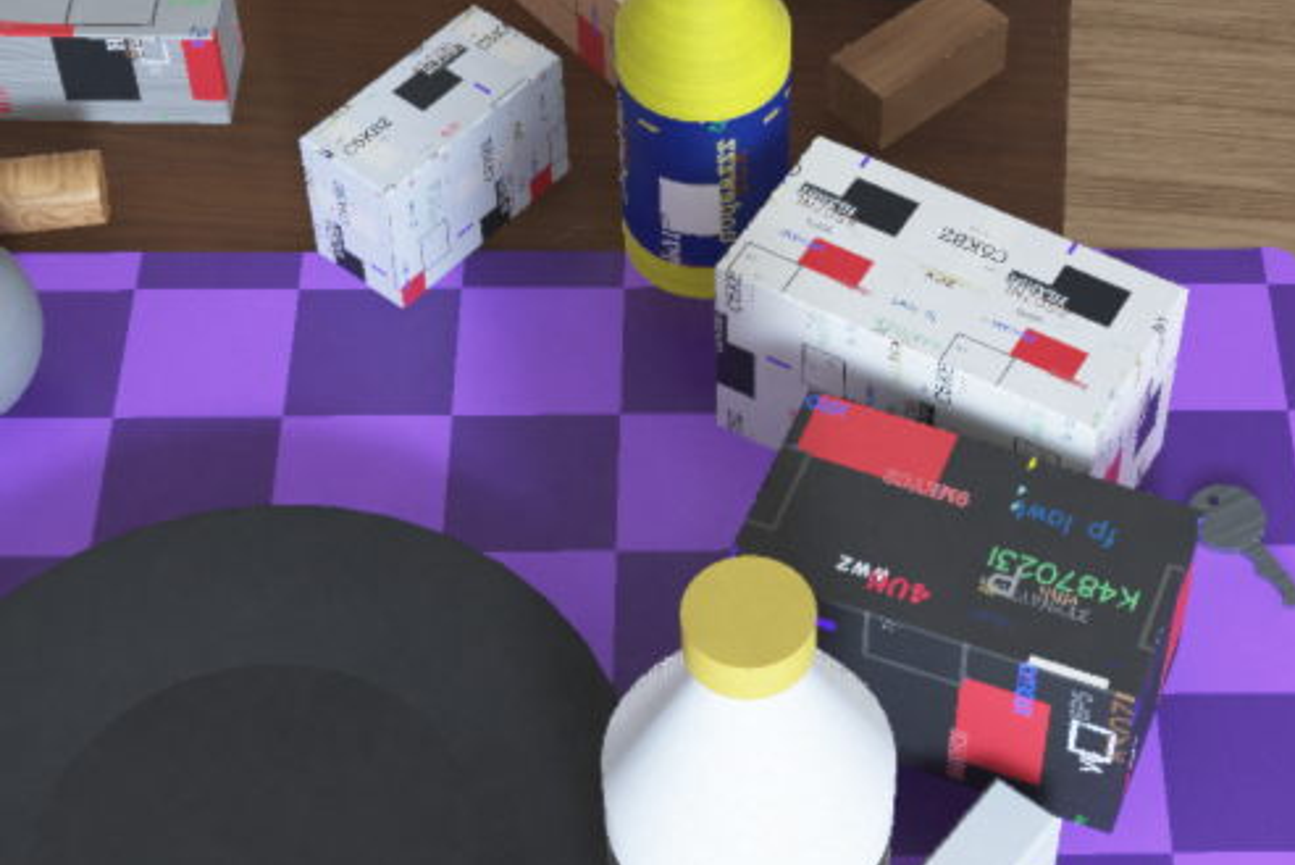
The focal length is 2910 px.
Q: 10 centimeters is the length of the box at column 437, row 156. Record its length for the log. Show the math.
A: Actual size: about 10.0 cm (from the question)
No estimate is needed, so the answer is 10.0 cm.
